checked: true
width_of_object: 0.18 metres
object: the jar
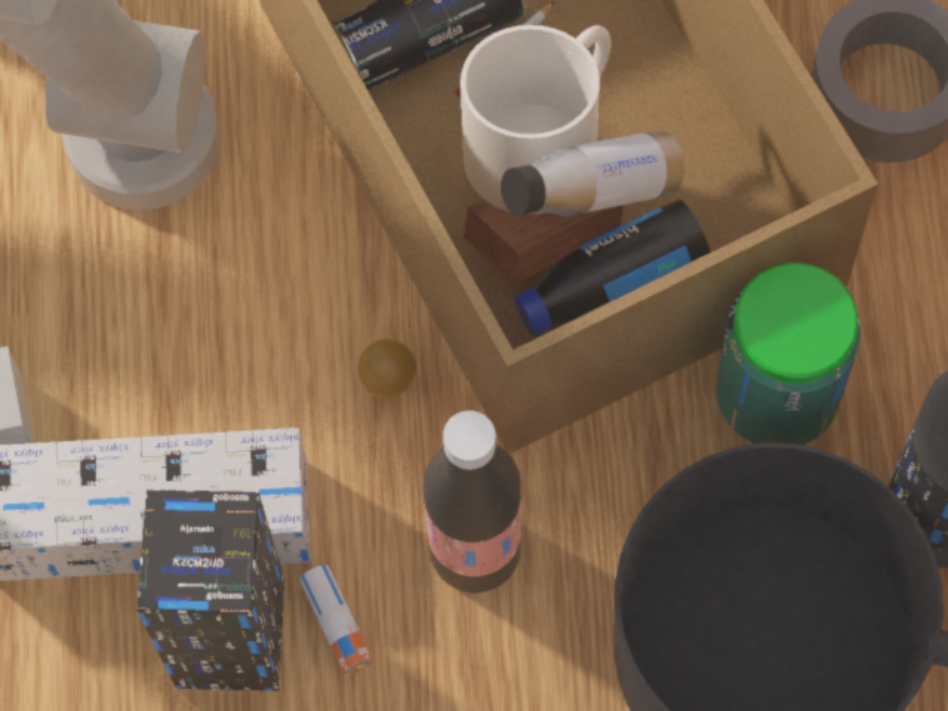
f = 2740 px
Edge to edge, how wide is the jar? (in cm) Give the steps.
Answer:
Actual size = 18.0 cm (as stated)
There's nothing to calculate: the width is 18.0 cm.
